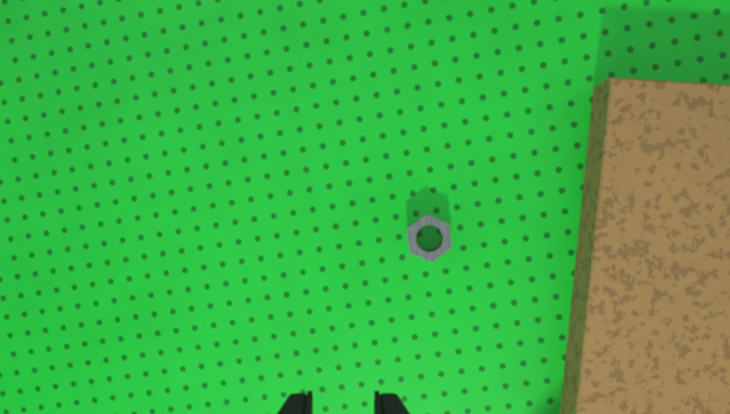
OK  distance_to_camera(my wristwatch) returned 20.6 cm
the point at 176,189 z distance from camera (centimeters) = 29.6
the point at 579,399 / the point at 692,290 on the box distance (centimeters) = 6.5
